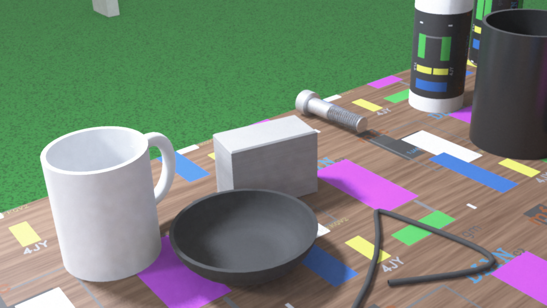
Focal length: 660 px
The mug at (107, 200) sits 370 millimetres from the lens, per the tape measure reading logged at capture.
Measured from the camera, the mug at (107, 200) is 370 millimetres away.
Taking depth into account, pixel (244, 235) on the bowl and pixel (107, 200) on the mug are 96 millimetres apart.
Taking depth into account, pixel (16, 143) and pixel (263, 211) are 1603 millimetres apart.
